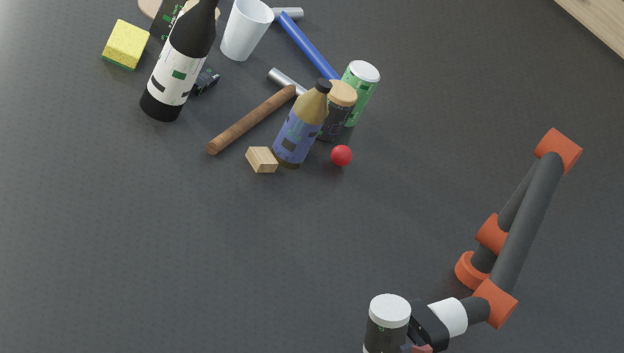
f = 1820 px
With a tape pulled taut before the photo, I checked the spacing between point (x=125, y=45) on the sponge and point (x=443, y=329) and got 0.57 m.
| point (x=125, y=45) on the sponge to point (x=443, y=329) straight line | 0.57 m |
